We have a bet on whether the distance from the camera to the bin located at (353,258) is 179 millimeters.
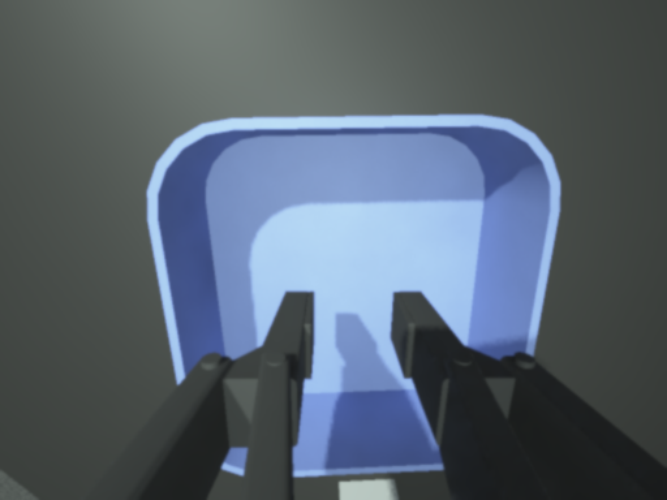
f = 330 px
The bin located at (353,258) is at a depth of 170 millimeters.
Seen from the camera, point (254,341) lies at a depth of 181 millimeters.
